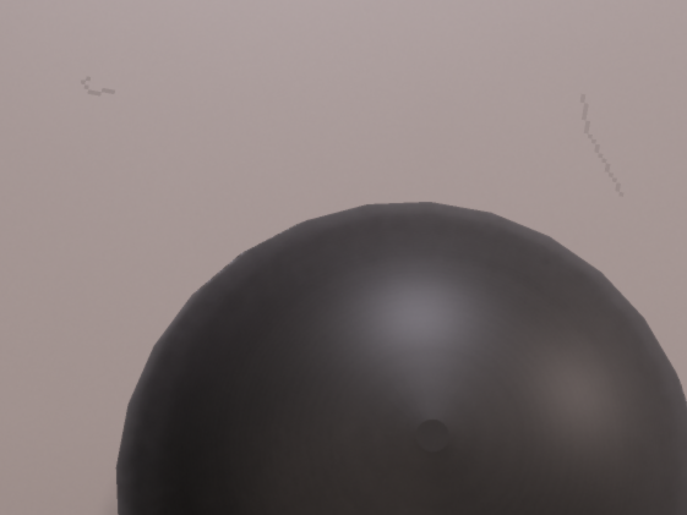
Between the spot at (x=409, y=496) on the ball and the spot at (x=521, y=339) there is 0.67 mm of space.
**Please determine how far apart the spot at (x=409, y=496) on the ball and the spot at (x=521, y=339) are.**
It looks closer to 21 mm, so I'd double-check that 0.67 mm.

